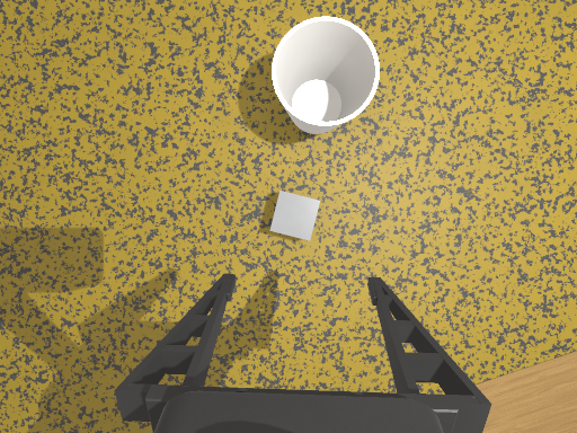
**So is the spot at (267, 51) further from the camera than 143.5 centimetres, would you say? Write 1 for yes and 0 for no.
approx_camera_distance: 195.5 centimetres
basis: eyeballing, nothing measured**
0

